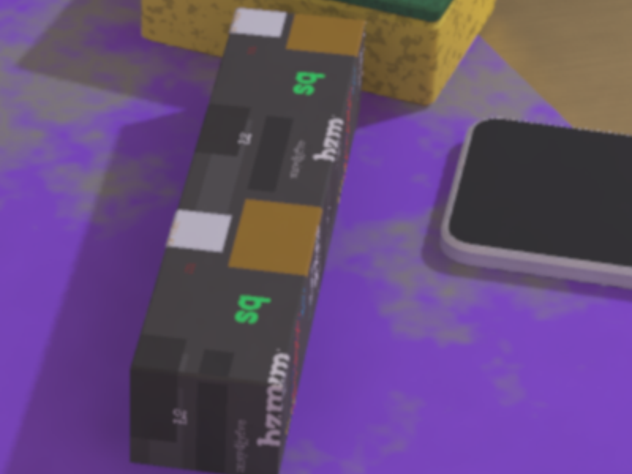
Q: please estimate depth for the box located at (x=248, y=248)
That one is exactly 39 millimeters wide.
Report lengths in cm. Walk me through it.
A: True span: about 3.9 cm, as given
Endpoints: (173, 225), (325, 259)
Apparent span = sqrt((325 - 173)^2 + (259 - 225)^2) = 156 px
Focal length: about 2780 px
Distance = focal length * true span / apparent span = 2780 * 3.9 / 156 = 69.5 cm
